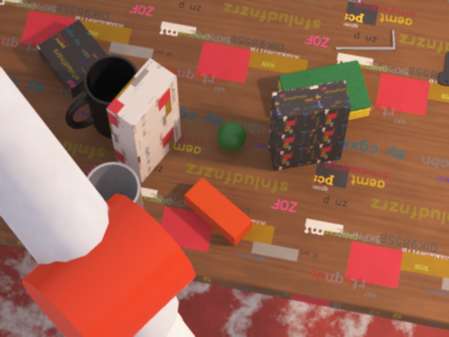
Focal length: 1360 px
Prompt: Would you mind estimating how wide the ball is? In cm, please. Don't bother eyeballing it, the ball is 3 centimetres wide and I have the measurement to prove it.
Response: 3 centimetres wide.

